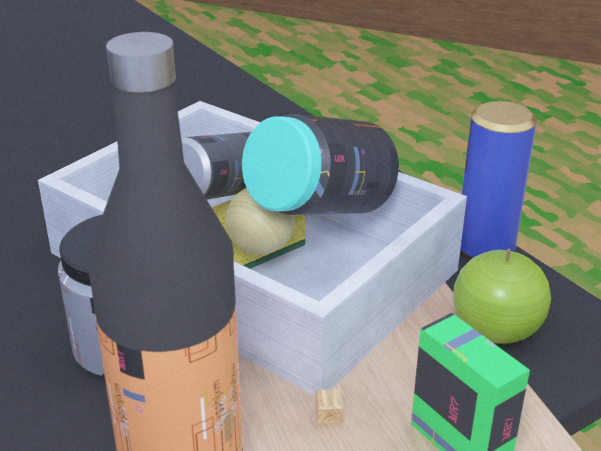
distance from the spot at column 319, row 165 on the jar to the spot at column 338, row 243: 161 millimeters
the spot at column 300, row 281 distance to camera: 748 millimeters
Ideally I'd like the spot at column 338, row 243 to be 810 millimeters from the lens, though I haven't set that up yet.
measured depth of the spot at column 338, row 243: 796 millimeters
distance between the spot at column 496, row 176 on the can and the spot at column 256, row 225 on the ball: 203 millimeters
